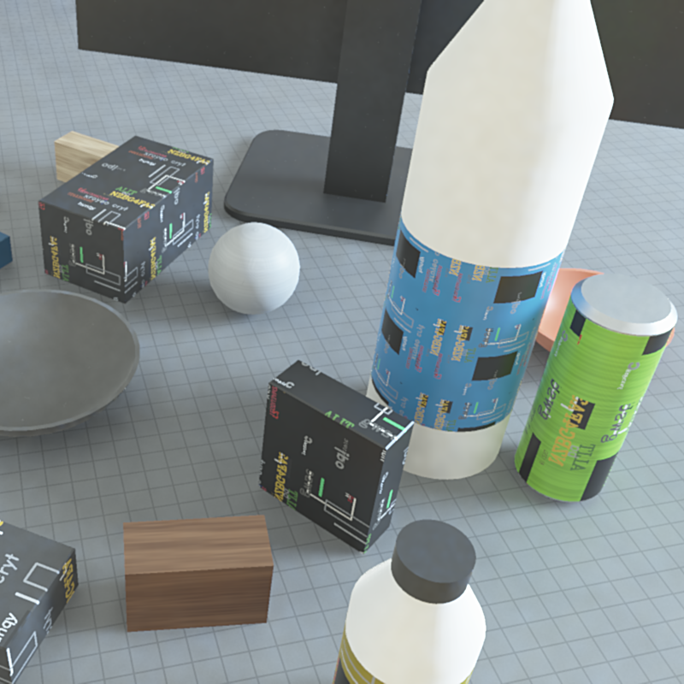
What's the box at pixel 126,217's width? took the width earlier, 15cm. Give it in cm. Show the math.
Actual size = 15.0 cm (from the question)
So the width is 15.0 cm.
